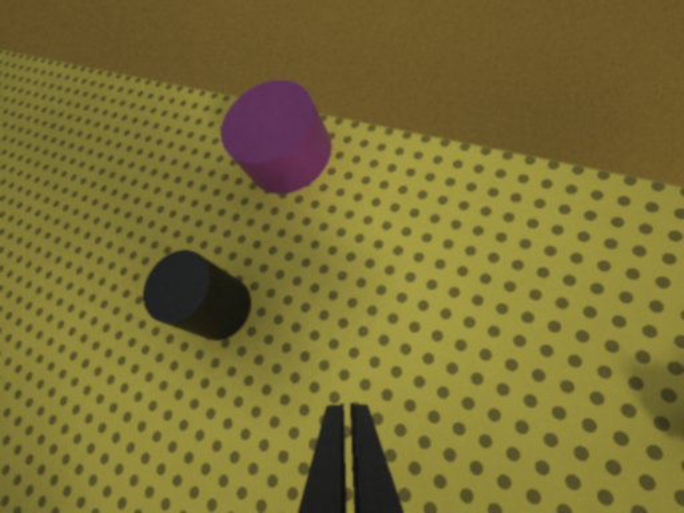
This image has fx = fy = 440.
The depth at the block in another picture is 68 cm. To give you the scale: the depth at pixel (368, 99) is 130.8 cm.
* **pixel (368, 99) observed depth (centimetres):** 130.8
